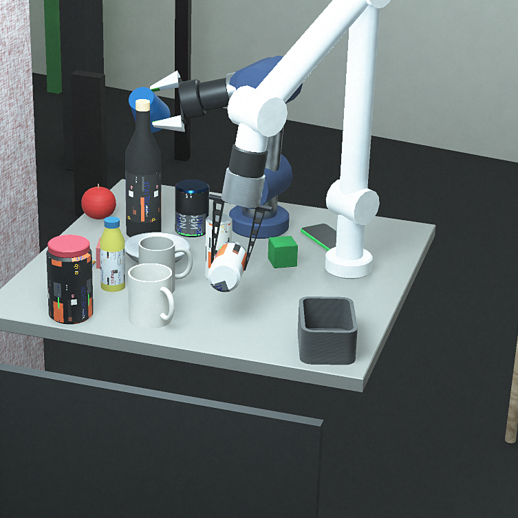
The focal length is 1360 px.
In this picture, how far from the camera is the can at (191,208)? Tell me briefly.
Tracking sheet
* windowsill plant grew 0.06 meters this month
About 2.94 meters from the camera.
